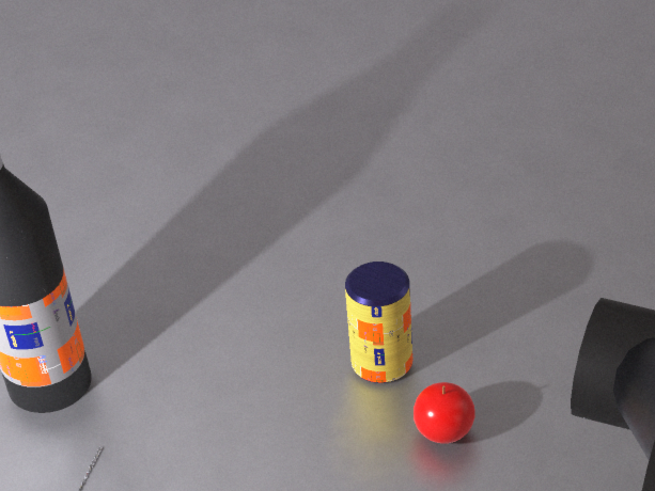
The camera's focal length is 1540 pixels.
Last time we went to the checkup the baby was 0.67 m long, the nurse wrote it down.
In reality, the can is 0.06 m wide.
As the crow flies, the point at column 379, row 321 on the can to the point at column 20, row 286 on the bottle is 0.35 m.
